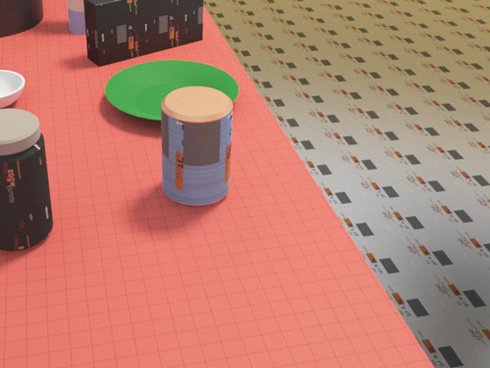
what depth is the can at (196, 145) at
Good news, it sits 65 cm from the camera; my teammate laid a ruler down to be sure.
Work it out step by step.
Distance = 65.0 cm (as stated)
So the depth is 65.0 cm.
